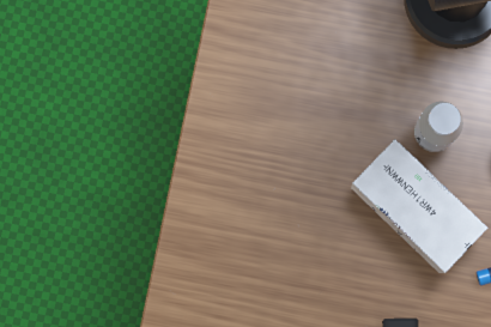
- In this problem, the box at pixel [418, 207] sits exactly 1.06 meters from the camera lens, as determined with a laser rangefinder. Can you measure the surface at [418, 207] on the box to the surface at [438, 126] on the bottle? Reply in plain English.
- Straight line: 0.07 meters.
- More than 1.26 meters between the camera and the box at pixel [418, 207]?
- No
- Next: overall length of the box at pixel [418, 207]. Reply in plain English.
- 0.1 meters end to end.
